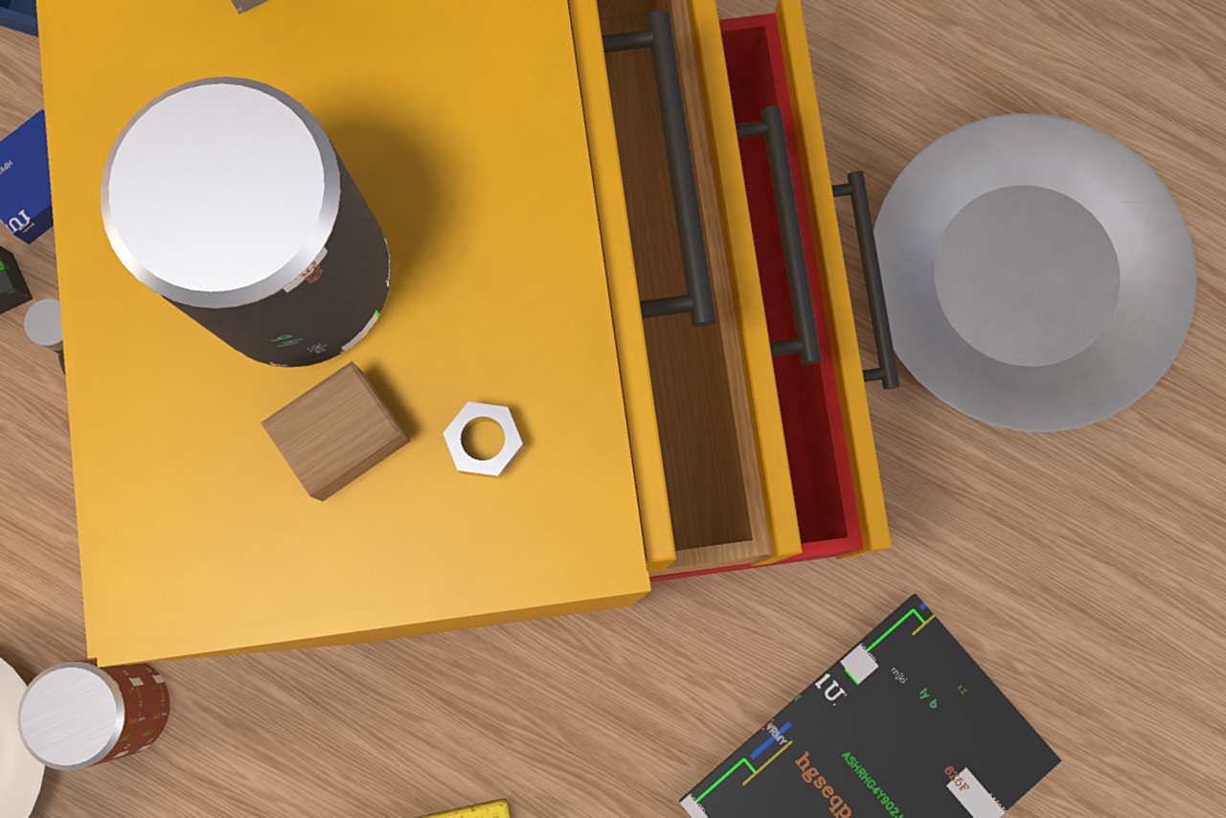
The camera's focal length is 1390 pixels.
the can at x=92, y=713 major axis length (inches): 5
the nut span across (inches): 1
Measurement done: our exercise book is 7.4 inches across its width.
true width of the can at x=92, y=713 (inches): 3
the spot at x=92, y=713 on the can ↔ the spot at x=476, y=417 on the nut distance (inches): 23
